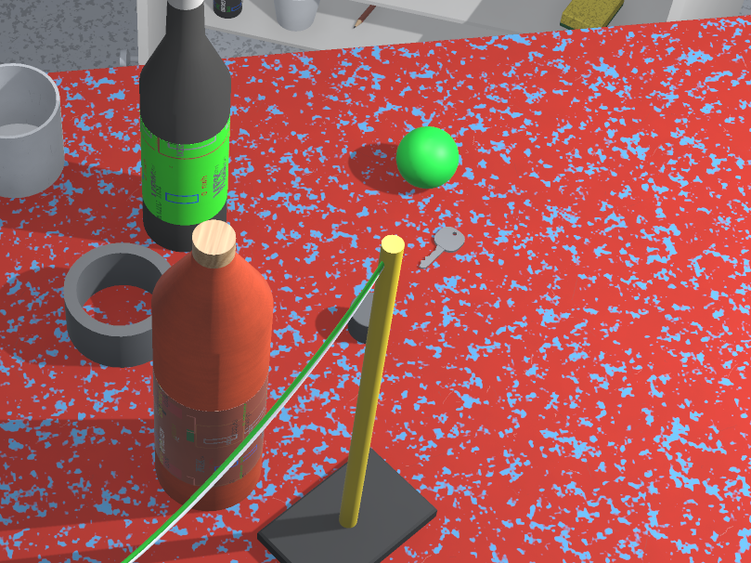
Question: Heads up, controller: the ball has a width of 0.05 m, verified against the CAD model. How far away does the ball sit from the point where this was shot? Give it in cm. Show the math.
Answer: Real span = 5.0 cm, as given
Edge pixels: (396, 157), (458, 157)
Span in pixels = 458 - 396 = 62 px
Focal length ~ 1780 px
Distance = focal length * real span / span in pixels = 1780 * 5.0 / 62 = 143.5 cm
